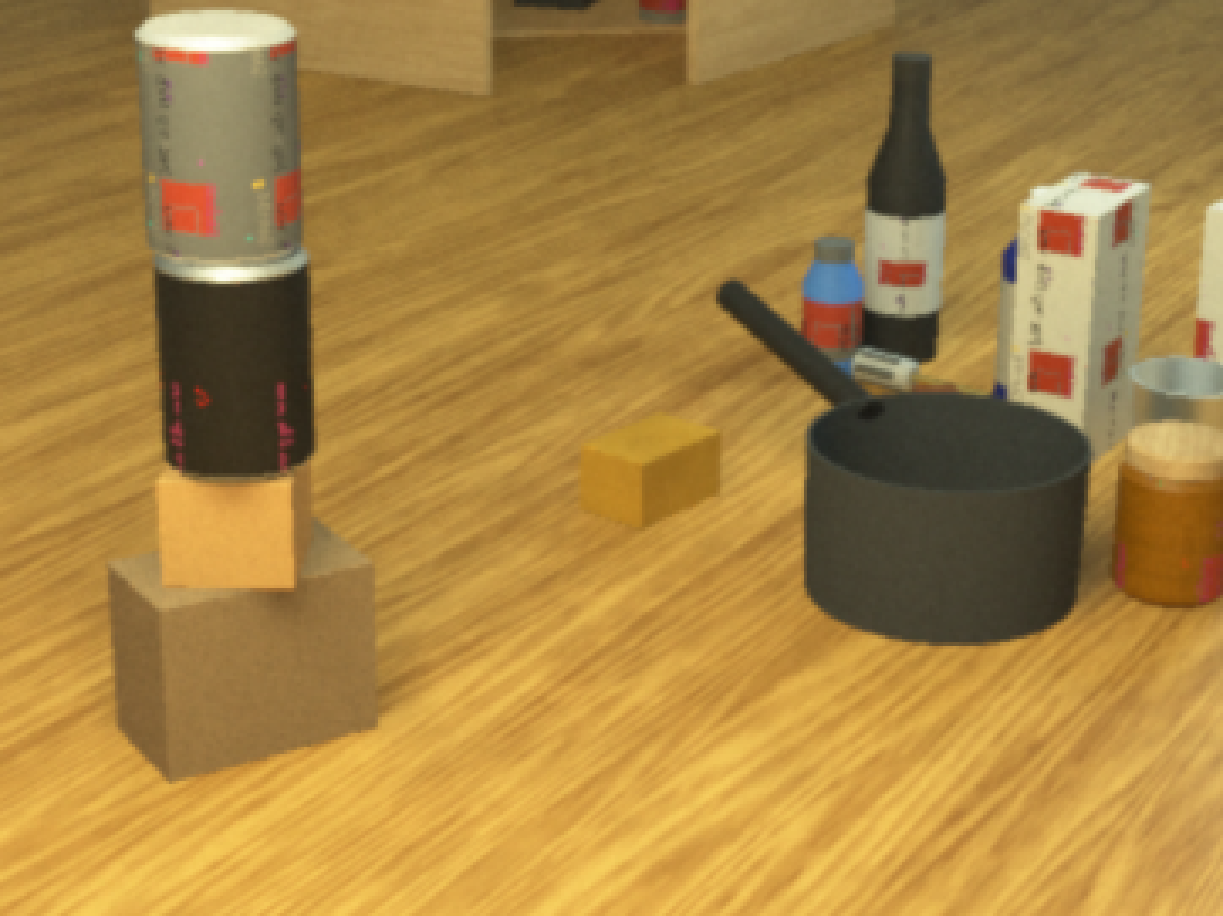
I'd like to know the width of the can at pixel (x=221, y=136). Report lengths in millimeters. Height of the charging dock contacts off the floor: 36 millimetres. 71 millimetres
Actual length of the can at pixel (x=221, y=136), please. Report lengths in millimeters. 119 millimetres
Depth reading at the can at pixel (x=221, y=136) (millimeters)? 1176 millimetres
